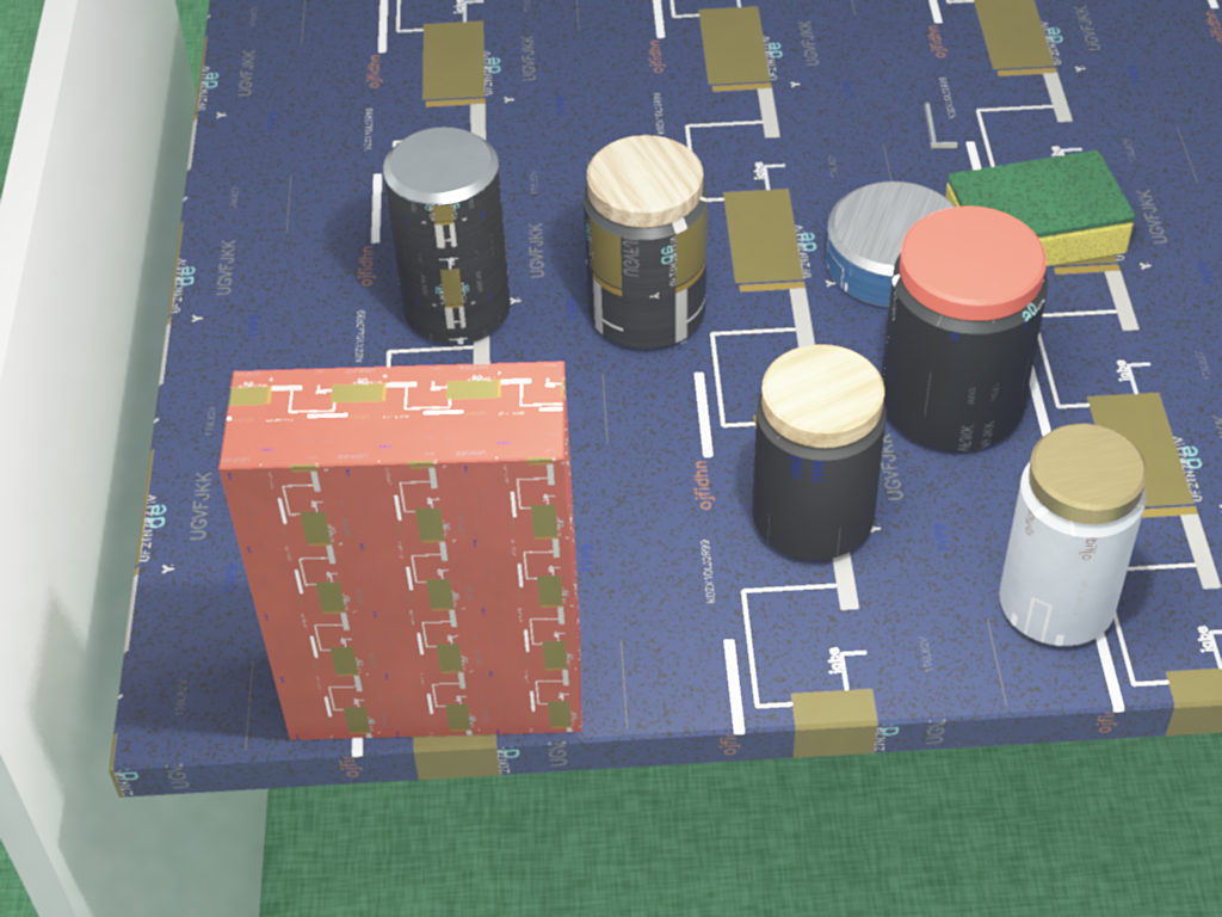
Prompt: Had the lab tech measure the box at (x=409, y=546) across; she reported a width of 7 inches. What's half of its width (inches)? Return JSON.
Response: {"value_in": 3.5}

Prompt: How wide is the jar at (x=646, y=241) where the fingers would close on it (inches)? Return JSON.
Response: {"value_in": 3.2}

